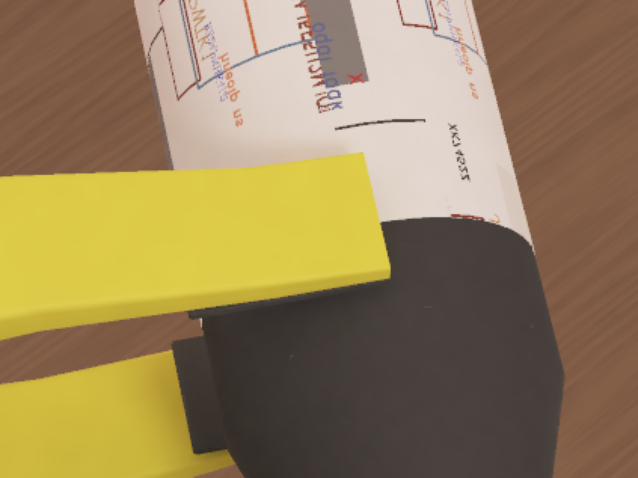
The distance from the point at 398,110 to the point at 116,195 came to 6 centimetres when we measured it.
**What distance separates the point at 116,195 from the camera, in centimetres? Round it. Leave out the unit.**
66

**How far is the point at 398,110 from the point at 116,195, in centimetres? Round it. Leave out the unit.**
6

